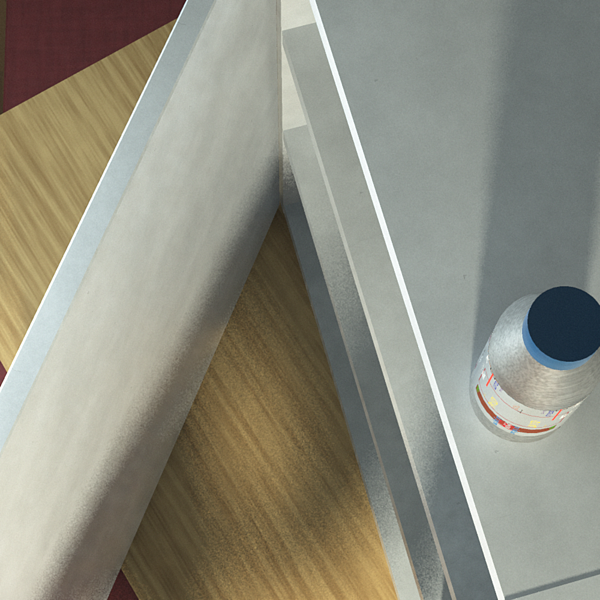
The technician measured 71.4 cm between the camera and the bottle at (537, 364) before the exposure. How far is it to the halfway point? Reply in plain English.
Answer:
It works out to 35.7 cm.
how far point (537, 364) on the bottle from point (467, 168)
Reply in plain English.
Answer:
Straight line: 20.3 cm.
